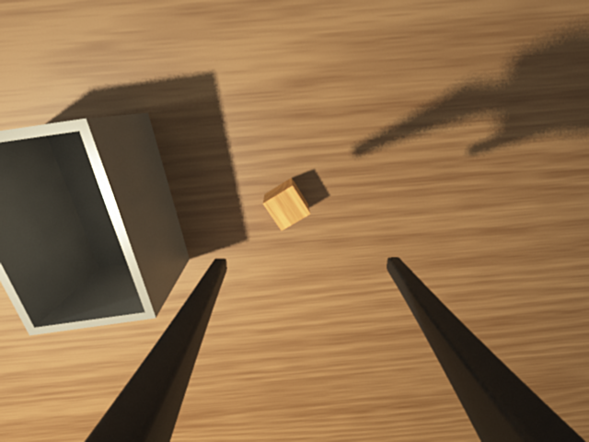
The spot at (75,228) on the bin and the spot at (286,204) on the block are 18.7 cm apart.
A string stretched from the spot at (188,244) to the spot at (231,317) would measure 9.1 cm.
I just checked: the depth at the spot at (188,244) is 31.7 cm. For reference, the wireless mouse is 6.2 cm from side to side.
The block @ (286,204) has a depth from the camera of 27.5 cm.
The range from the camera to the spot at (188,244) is 31.7 cm.
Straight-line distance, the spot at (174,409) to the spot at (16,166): 24.5 cm.
